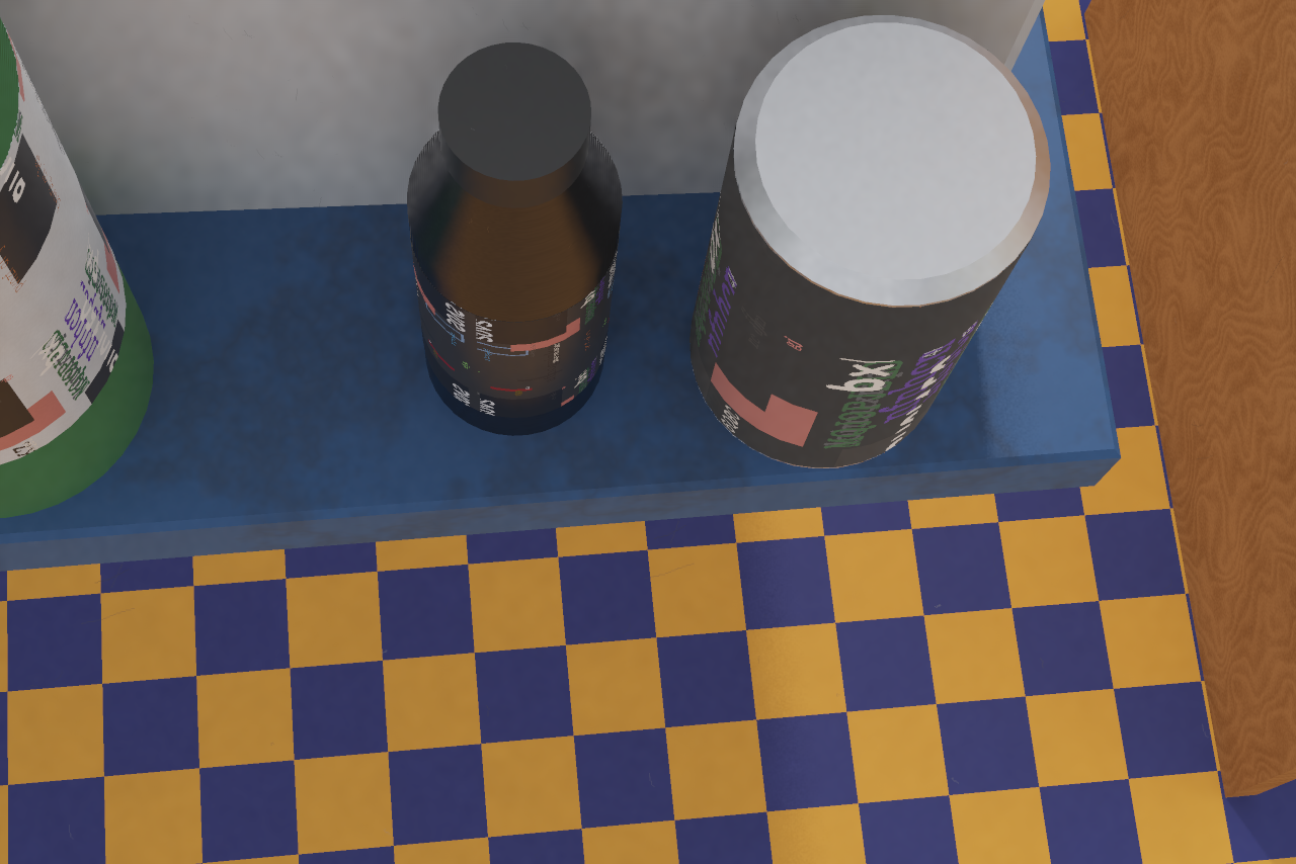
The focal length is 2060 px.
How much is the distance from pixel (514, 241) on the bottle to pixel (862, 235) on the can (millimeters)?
71 mm.

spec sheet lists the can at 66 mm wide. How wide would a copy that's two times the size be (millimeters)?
132 mm.

